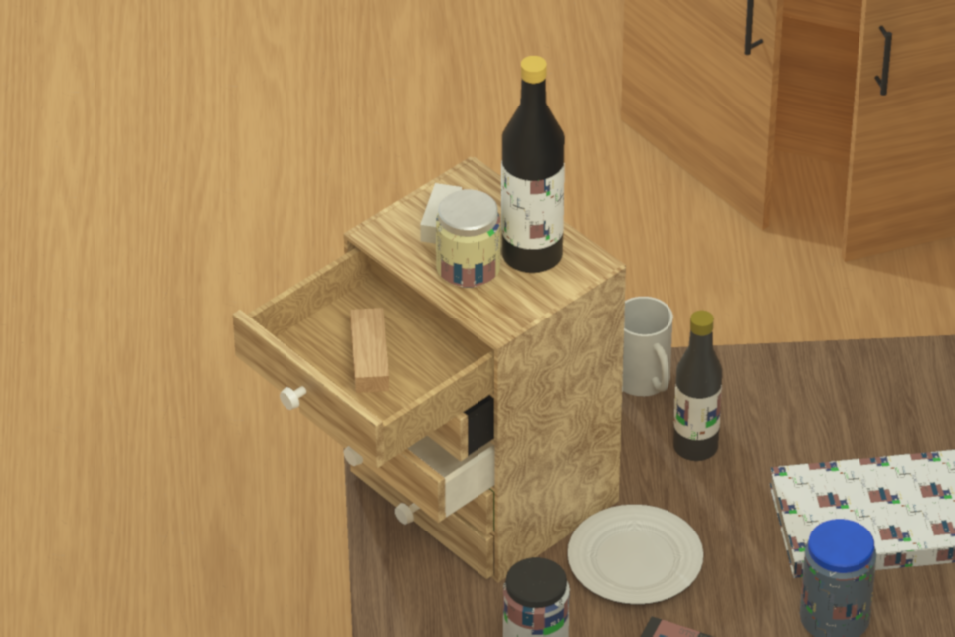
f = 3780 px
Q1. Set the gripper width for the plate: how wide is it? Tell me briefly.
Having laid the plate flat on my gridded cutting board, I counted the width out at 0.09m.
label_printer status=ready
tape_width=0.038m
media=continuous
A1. In reality, the plate is 0.09m wide.

